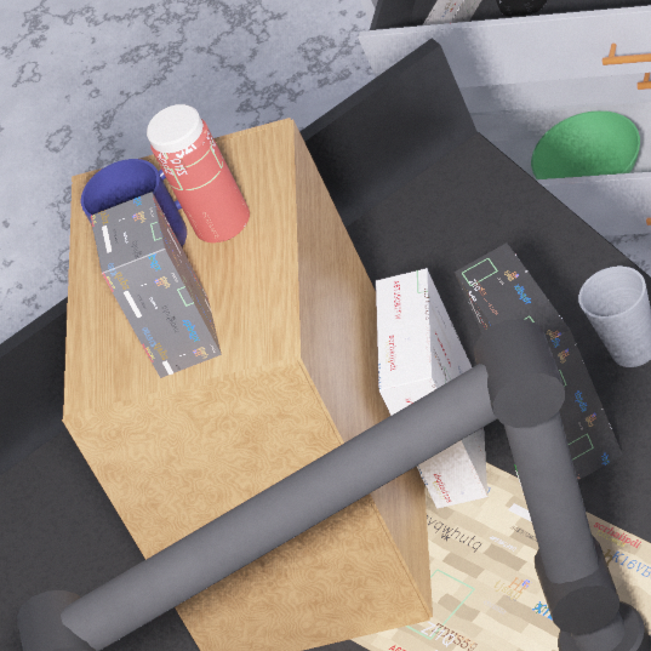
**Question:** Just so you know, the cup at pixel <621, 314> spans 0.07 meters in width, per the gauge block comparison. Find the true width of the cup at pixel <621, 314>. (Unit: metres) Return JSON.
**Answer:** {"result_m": 0.07}

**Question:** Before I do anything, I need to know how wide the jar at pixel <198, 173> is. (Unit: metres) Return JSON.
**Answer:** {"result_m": 0.06}

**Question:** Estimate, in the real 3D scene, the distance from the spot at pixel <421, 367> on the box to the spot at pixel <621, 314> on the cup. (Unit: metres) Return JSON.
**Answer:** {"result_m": 0.26}

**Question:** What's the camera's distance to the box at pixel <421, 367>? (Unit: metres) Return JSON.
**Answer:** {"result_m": 3.66}

